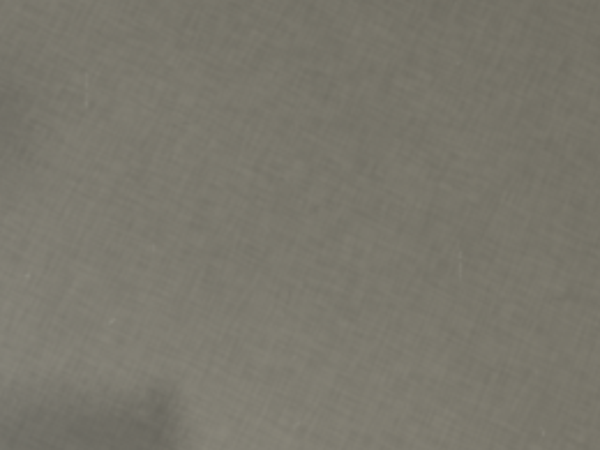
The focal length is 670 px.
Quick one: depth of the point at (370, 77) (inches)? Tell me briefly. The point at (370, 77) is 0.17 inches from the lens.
0.17 inches can't be right. It looks like about 14 inches.

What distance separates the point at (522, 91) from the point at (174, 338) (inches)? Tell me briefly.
~8 inches

